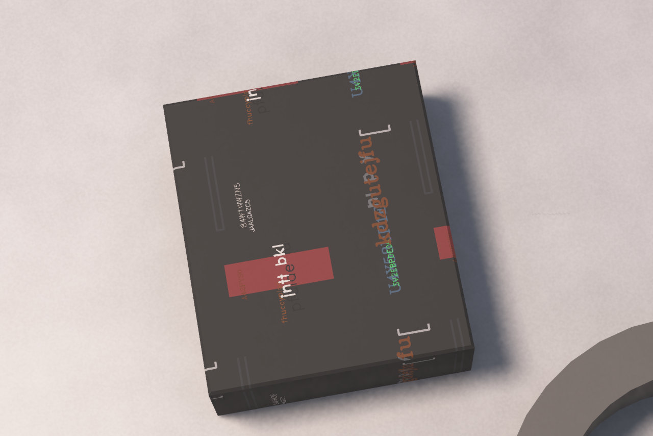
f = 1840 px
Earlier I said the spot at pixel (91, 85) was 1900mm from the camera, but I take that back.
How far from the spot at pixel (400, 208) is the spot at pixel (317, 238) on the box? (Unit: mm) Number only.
23

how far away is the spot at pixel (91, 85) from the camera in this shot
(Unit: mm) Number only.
527

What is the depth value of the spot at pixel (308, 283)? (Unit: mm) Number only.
479

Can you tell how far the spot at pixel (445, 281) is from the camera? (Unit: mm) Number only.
478

